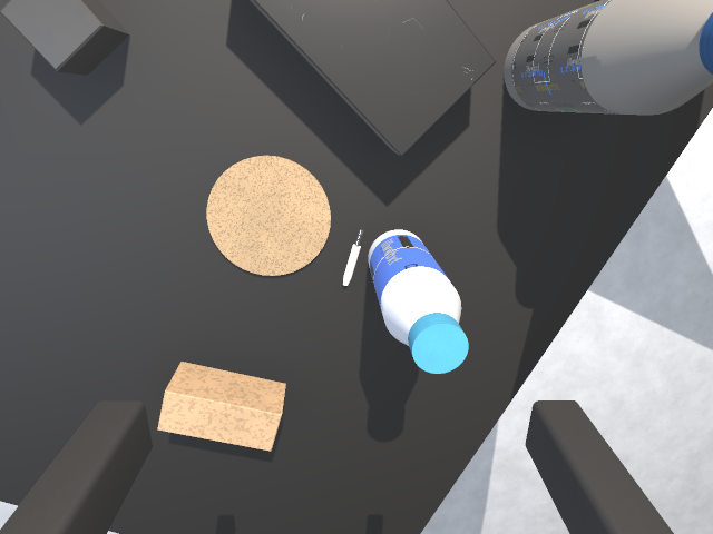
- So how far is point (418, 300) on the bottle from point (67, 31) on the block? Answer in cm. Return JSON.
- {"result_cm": 26.4}
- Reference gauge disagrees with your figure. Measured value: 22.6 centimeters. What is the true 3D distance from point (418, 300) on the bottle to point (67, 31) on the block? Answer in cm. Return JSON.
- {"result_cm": 22.6}
